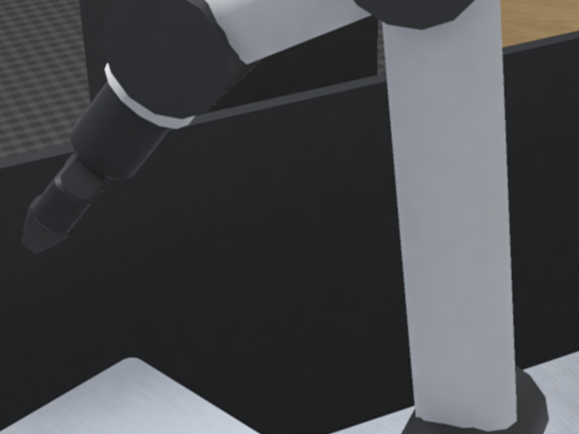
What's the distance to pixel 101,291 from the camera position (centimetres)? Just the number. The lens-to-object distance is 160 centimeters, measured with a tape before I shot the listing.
160

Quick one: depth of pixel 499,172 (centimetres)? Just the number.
91.3

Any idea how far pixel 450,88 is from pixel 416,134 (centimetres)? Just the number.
4.3

